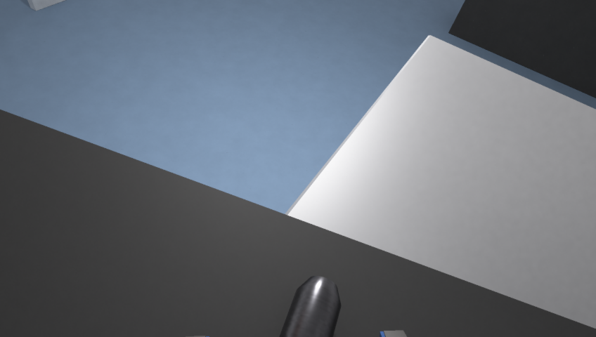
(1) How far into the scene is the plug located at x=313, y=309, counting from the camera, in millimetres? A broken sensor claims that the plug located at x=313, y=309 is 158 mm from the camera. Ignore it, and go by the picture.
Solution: ~143 mm
